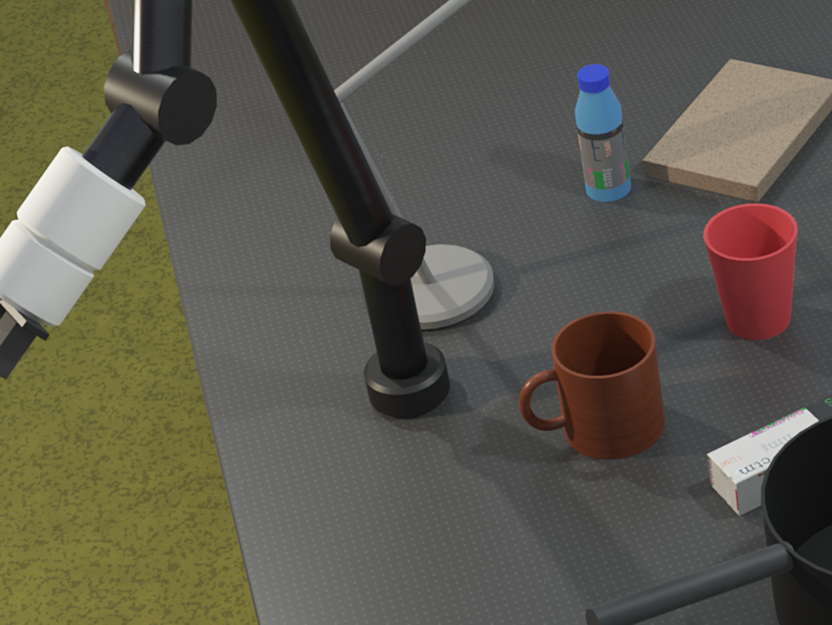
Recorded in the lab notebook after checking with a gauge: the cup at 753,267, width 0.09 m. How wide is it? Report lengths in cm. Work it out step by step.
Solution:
True size = 9.0 cm (as stated)
So the width is 9.0 cm.
